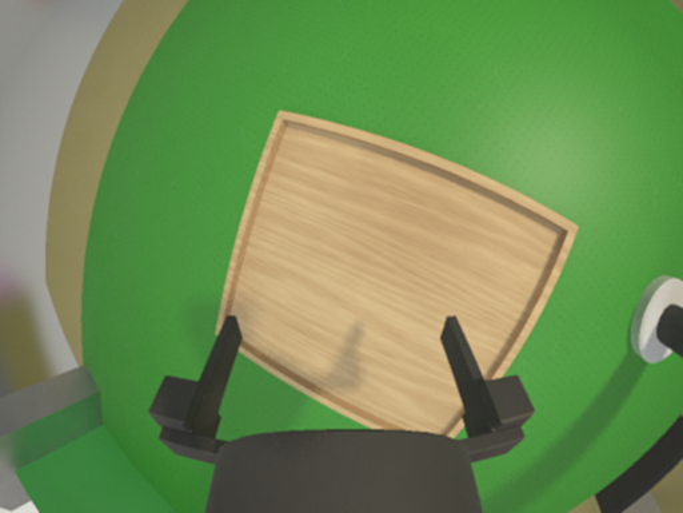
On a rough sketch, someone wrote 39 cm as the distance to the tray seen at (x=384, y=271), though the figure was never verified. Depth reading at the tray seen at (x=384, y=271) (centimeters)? approximately 23.6cm
